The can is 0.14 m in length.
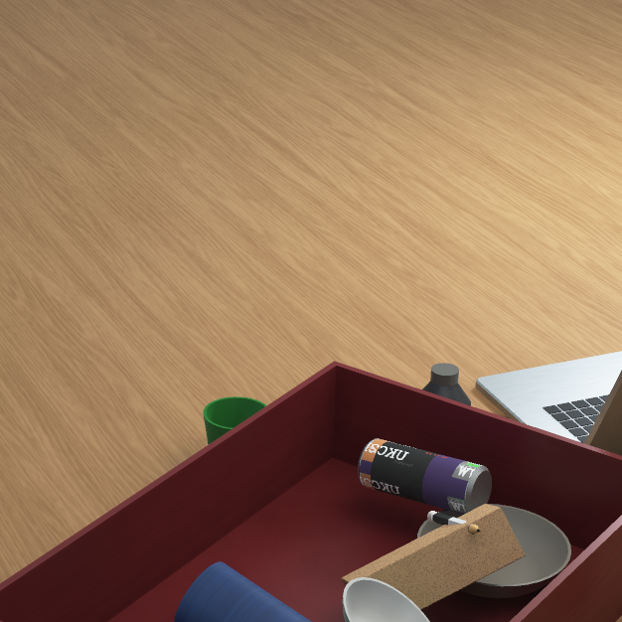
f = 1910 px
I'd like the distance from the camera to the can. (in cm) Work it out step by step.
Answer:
Real size ≈ 14.0 cm (from the question)
Endpoints: (358, 459), (490, 494)
Size in pixels = √((490 − 358)² + (494 − 459)²) = 137 px
Distance = focal length × real size ÷ size in pixels = 1910 × 14.0 ÷ 137 = 195.2 cm
